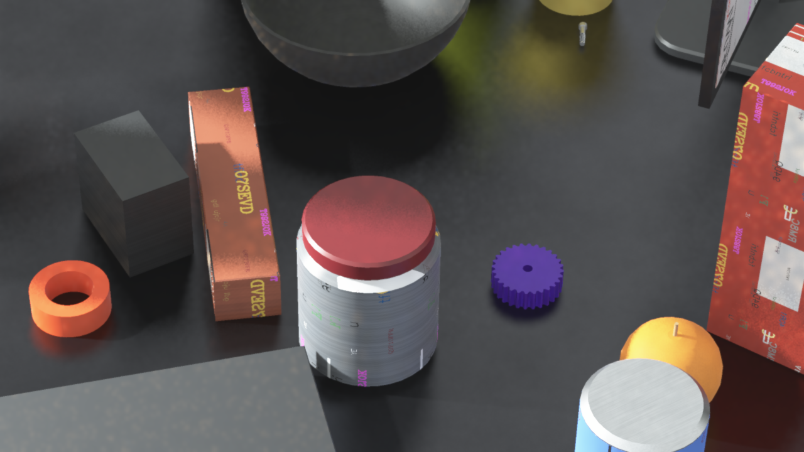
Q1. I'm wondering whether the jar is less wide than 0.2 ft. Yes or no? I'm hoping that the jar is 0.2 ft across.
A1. no

